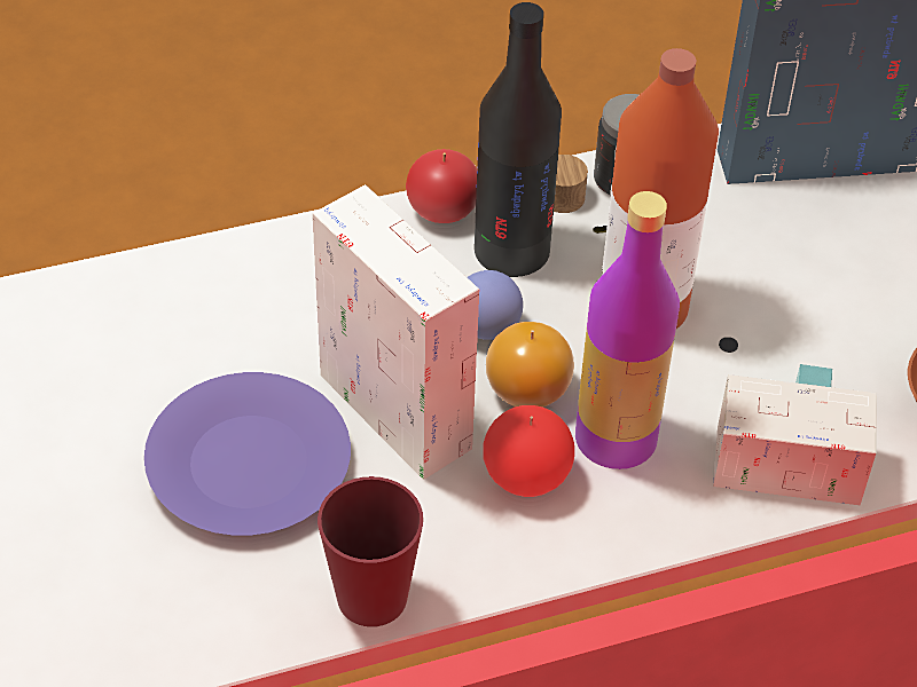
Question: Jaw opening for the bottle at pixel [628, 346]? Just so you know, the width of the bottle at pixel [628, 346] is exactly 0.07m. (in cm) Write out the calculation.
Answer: Real span ≈ 7.0 cm (as stated)
No estimate is needed, so the answer is 7.0 cm.
